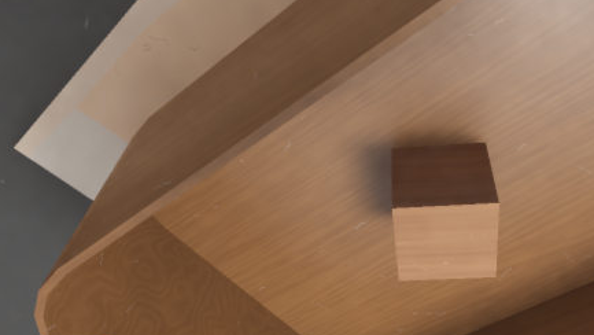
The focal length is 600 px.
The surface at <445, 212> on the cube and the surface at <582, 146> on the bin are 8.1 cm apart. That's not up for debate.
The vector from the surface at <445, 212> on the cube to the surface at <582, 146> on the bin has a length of 8.1 cm.
